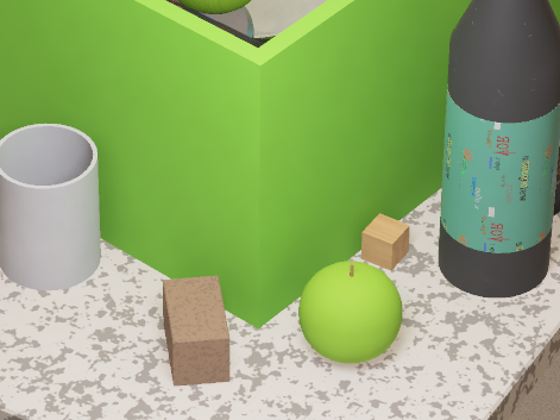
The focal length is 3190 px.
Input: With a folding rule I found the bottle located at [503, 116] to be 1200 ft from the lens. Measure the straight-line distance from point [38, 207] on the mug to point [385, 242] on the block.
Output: Close to 0.8 ft.
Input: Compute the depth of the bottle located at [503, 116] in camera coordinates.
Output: It looks closer to 6.8 ft, so I'd double-check that 1200 ft.
